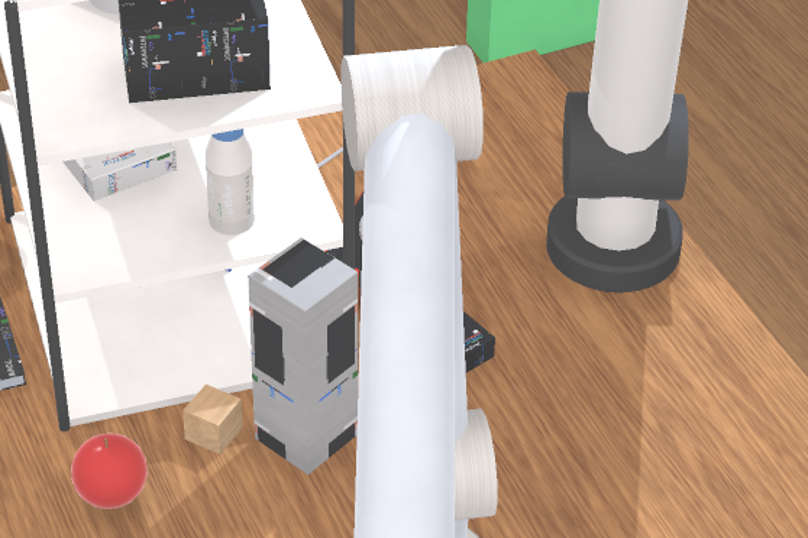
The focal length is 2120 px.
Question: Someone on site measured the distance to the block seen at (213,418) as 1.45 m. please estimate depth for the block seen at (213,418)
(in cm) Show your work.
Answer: Depth ≈ 145.0 cm (from the question)
Answer: 145.0 cm
